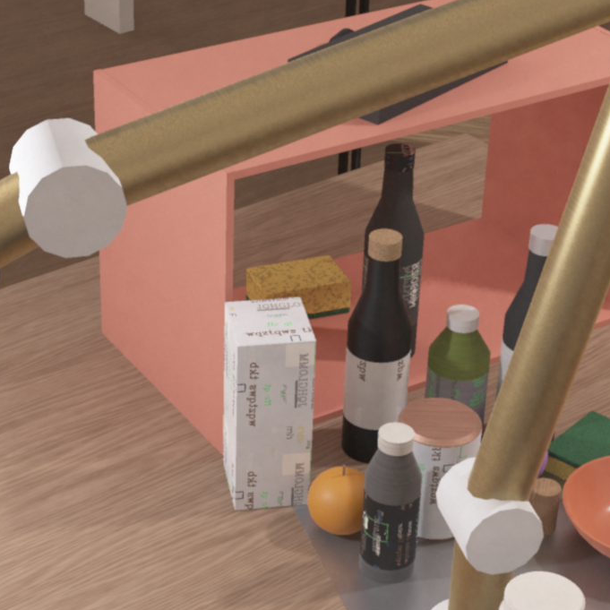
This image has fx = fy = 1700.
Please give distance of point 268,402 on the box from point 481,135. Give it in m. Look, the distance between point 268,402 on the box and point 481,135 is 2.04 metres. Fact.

2.04 metres

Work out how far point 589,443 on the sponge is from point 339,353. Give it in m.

0.32 metres

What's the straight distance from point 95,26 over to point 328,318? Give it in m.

3.09 metres

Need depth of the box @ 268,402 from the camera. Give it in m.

1.63 metres

